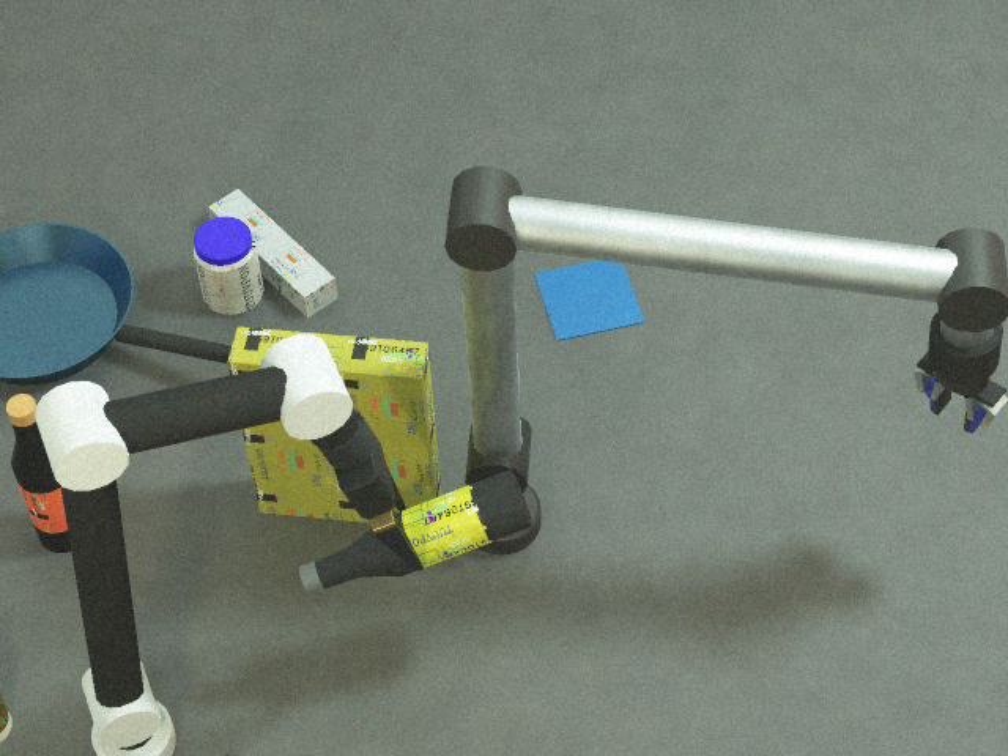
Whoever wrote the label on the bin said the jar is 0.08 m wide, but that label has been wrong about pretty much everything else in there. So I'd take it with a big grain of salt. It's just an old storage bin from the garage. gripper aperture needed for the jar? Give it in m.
The jar has a width of 0.07 m.

